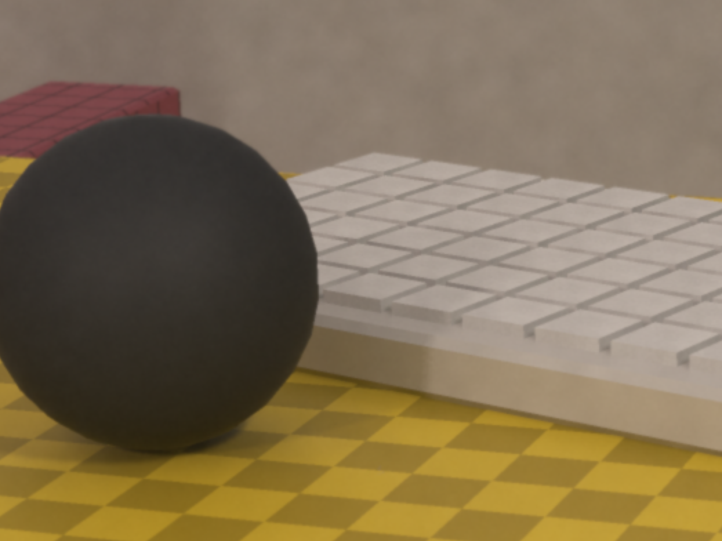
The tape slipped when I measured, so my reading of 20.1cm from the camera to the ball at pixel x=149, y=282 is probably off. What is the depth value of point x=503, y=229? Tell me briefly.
70cm or so.
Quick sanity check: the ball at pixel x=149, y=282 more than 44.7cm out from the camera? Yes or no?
Yes.
